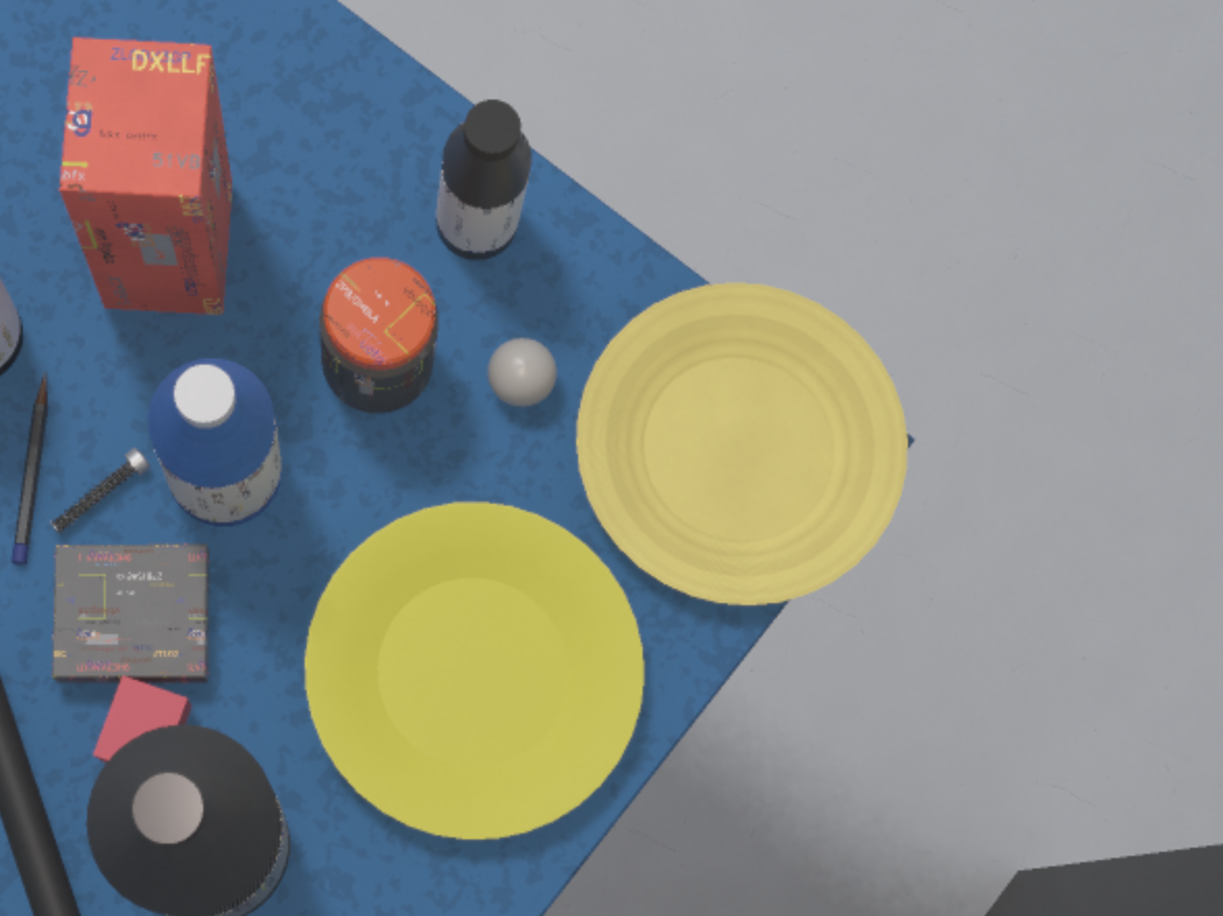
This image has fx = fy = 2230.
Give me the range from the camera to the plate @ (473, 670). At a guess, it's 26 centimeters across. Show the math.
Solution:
Real size ≈ 19.1 cm
Edge pixels: (354, 551), (594, 791)
Size in the image = √((594 - 354)² + (791 - 551)²) = 339 px
Depth = focal length × real size / size in the image = 2230 × 19.1 / 339 = 125.6 cm
